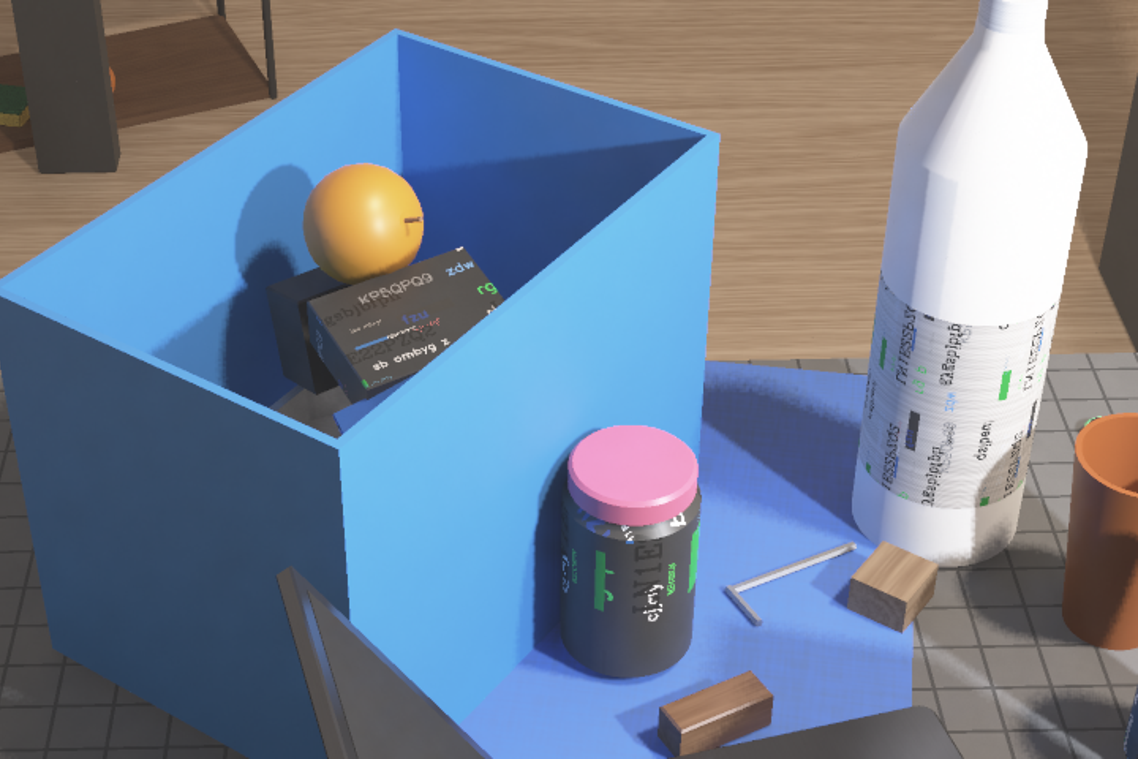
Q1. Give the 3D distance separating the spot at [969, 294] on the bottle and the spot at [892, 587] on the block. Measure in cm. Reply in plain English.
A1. Straight-line distance, the spot at [969, 294] on the bottle to the spot at [892, 587] on the block: 15.8 cm.

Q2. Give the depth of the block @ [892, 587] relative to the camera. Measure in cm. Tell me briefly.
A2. The block @ [892, 587] is at a depth of 104.4 cm.

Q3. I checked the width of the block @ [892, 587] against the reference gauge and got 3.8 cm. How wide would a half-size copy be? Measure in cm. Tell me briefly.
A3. That comes to 1.9 cm.

